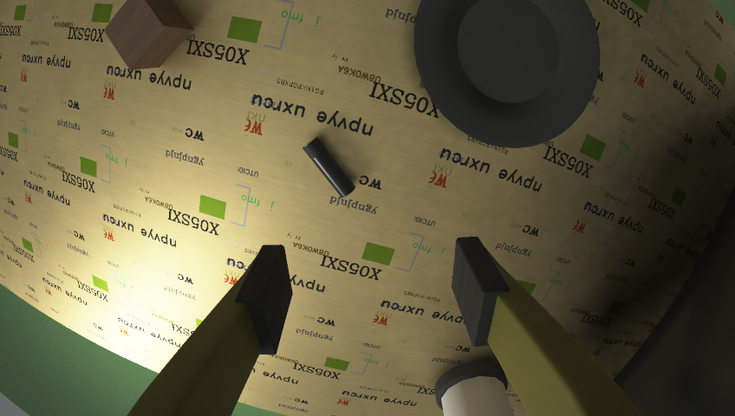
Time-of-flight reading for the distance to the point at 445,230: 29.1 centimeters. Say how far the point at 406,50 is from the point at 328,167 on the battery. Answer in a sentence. I get 10.5 centimeters.
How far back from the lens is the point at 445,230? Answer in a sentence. It's 29.1 centimeters.
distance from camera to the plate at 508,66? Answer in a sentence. The depth is 23.2 centimeters.
